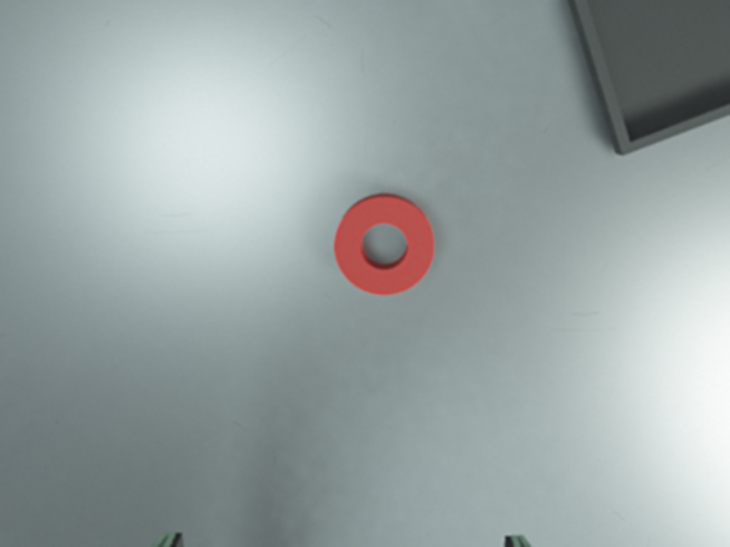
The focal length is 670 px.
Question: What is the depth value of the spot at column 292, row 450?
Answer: about 517 mm

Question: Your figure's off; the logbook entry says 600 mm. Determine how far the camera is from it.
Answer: 600 mm

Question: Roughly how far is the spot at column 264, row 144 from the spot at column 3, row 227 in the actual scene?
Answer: about 233 mm

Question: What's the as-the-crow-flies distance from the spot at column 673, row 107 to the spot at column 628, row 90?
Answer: about 37 mm

